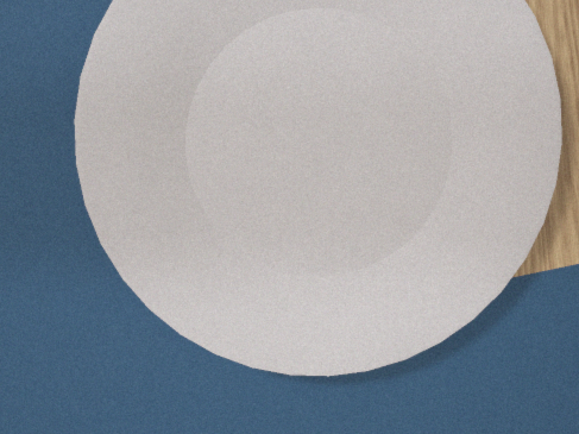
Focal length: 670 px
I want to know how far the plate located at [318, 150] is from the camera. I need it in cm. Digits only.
35

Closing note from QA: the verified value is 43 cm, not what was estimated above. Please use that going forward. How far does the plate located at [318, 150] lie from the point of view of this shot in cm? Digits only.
43

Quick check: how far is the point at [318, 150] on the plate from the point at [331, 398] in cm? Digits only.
18

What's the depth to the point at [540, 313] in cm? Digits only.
46

